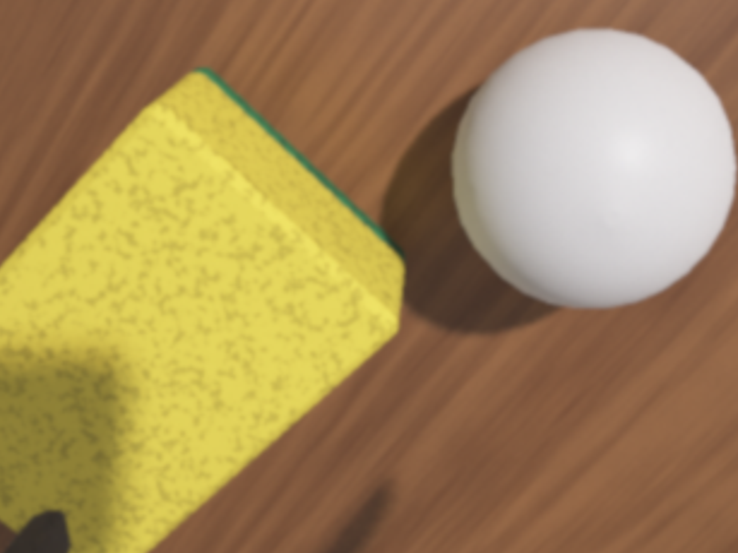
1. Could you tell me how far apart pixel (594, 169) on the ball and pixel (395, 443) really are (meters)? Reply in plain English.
Pixel (594, 169) on the ball and pixel (395, 443) are 0.116 m apart.
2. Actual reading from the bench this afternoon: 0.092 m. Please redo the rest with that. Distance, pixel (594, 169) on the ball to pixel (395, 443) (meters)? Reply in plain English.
A straight line from pixel (594, 169) on the ball to pixel (395, 443) would be 0.092 m long.
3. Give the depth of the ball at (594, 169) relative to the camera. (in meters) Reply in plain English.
In camera coordinates, the ball at (594, 169) has a depth of 0.131 m.
